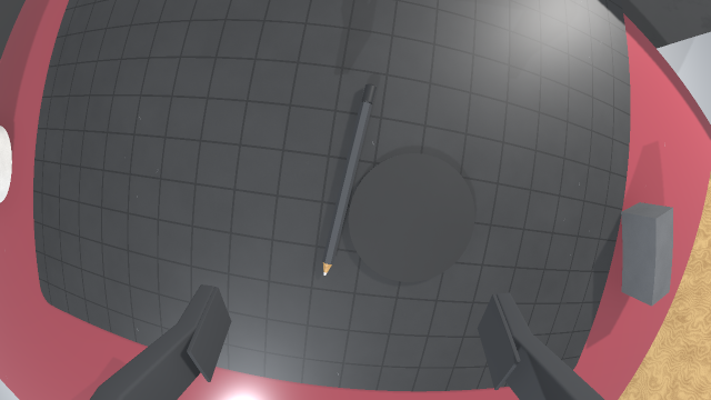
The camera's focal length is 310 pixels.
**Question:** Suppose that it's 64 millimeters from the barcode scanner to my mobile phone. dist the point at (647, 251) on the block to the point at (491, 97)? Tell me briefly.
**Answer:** approx 203 millimeters

